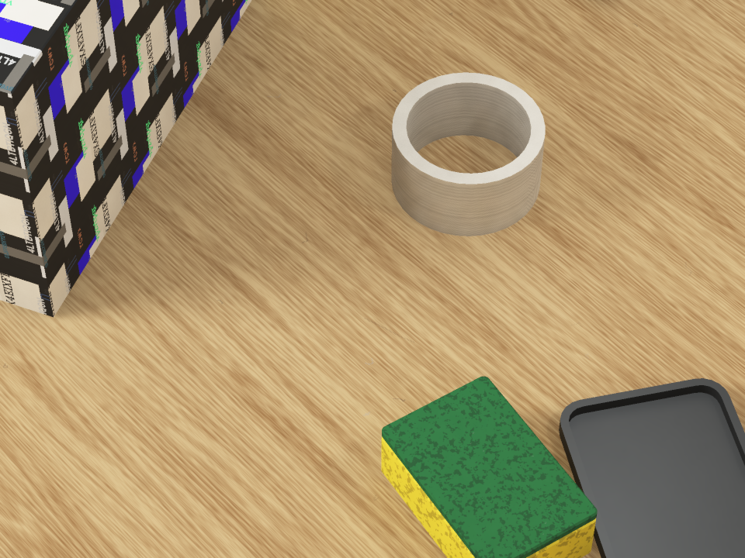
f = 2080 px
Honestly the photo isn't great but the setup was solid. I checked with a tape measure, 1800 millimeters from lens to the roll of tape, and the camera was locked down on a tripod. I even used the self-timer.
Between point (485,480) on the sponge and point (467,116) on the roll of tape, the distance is 399 millimeters.
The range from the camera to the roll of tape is 1800 millimeters.
